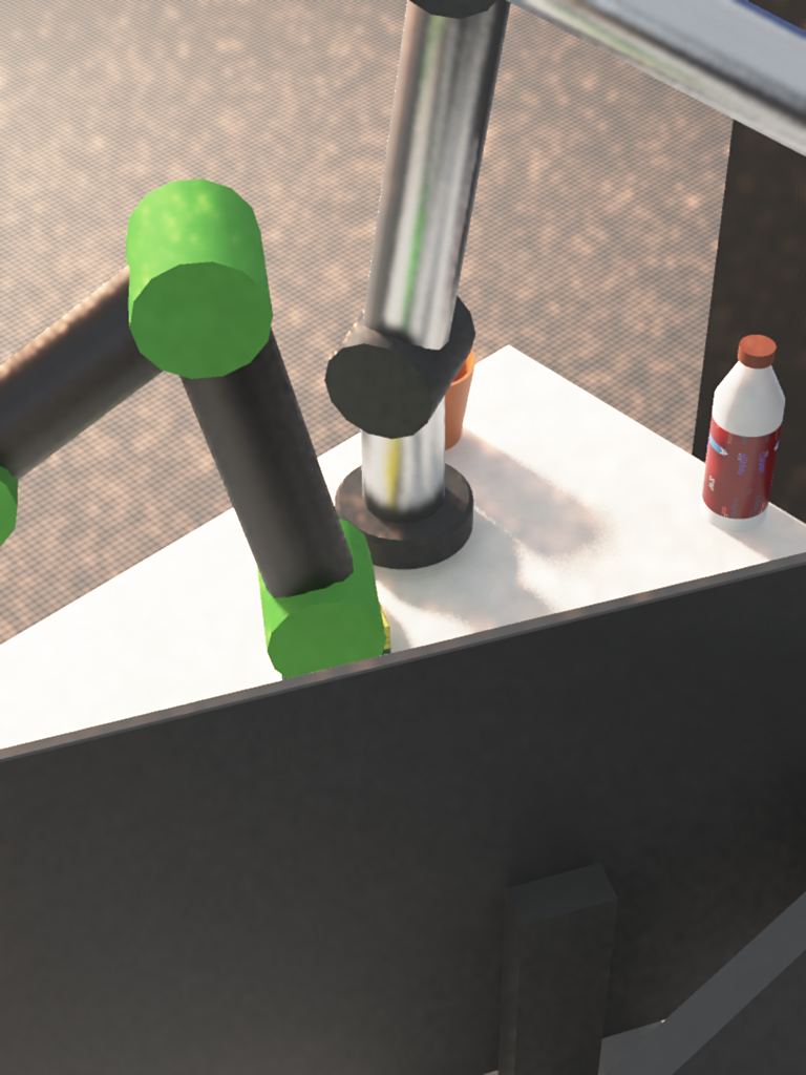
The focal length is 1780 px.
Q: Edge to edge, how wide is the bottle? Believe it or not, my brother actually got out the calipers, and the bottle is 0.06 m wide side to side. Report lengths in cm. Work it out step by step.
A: Physical size ≈ 6.0 cm (your figure)
There's nothing to calculate: the width is 6.0 cm.
